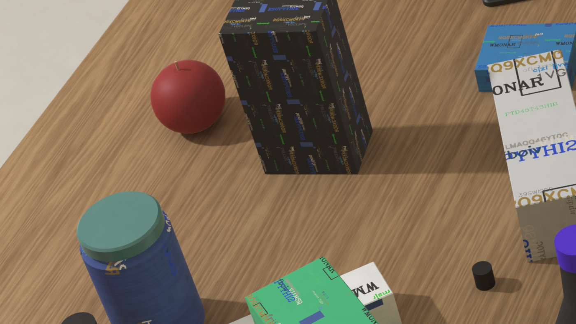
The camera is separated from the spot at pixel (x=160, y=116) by 5.7 ft.
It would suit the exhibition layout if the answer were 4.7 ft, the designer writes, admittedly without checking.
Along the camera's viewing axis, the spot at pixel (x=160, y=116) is 5.7 ft out.
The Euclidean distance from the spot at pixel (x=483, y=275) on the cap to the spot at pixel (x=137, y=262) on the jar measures 1 ft.
